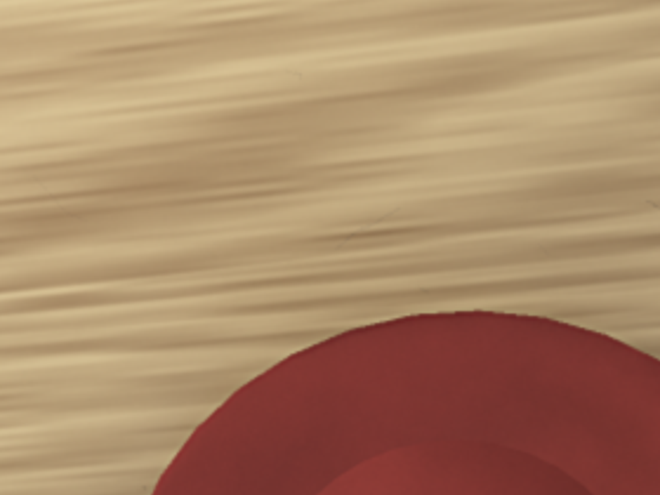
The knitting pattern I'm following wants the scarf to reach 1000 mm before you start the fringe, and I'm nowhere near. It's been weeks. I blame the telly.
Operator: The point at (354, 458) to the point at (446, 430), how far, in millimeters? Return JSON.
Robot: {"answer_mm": 28}
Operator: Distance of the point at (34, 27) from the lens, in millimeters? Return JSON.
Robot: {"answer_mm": 253}
